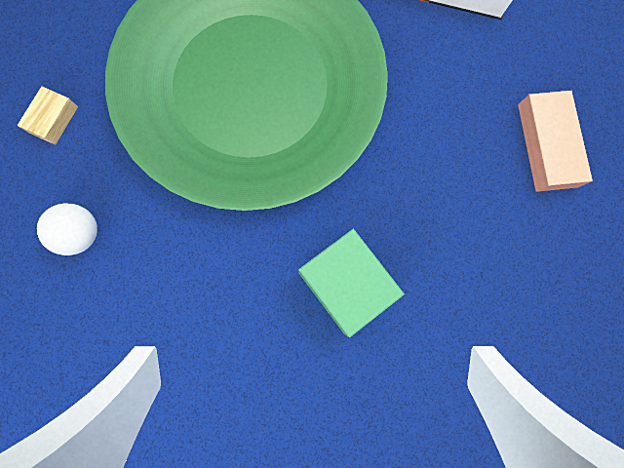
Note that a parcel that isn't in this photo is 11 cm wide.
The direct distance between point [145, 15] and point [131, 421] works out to 35.1 cm.
